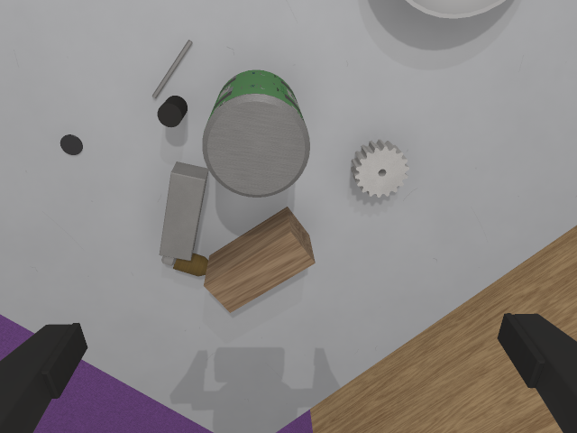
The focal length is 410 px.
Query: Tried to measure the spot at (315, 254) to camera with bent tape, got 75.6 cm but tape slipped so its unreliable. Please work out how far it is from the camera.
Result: About 45.4 cm
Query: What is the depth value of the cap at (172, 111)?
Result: About 34.2 cm
